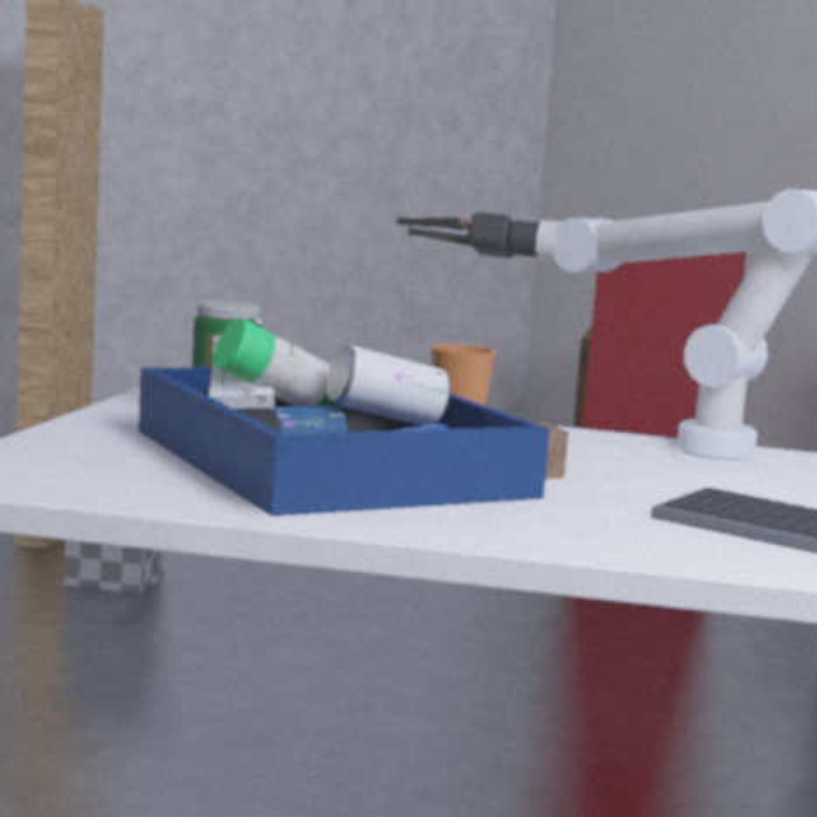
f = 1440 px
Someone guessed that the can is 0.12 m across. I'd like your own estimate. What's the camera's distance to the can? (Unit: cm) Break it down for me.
True size: about 6.2 cm
Endpoints: (381, 414), (395, 358)
Size in pixels = sqrt((395 - 381)^2 + (414 - 358)^2) = 58 px
Depth = focal length * true size / size in pixels = 1440 * 6.2 / 58 = 153.9 cm
